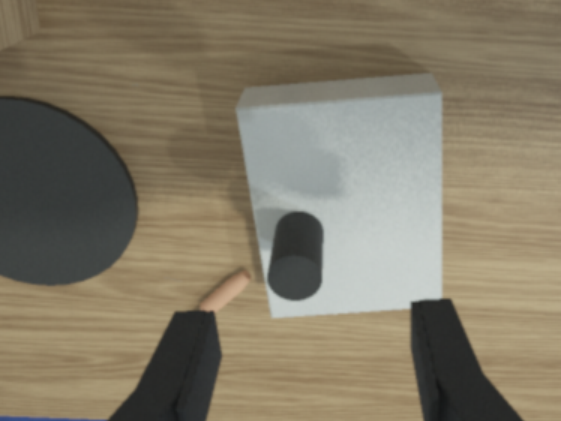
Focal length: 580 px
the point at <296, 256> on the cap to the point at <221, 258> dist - 7.6 centimeters
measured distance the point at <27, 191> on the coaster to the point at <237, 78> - 9.9 centimeters
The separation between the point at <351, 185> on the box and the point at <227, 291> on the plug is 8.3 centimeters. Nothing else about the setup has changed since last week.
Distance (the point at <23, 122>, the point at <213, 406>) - 16.7 centimeters
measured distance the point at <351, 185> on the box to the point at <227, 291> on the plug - 8.3 centimeters
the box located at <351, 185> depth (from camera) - 20.9 centimeters
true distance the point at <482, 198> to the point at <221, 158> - 10.9 centimeters
